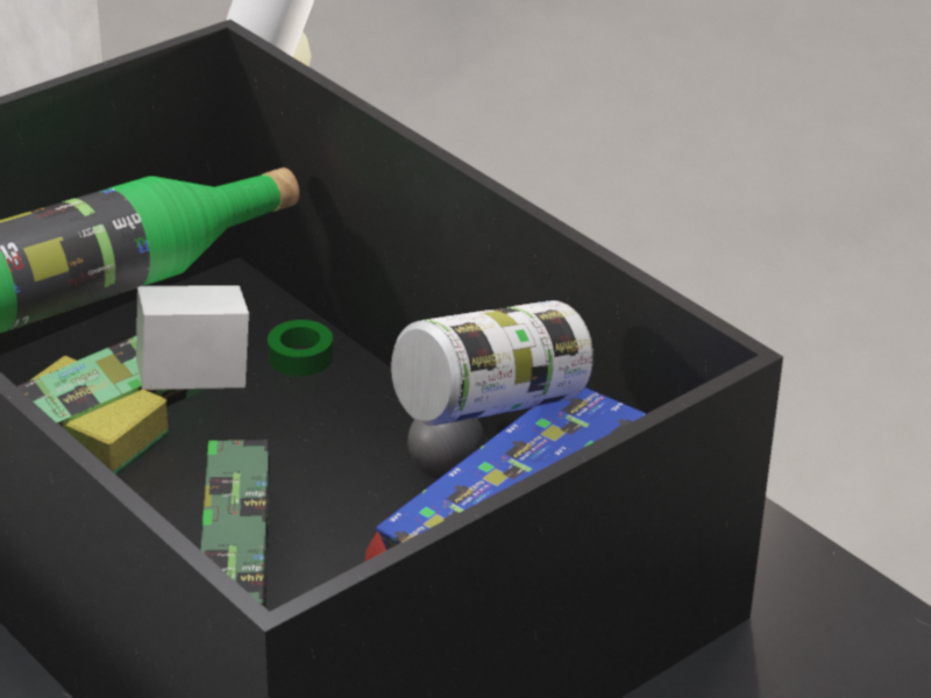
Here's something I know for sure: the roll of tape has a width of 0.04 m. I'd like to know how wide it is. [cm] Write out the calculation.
True size ≈ 4.0 cm (from the question)
So the width is 4.0 cm.
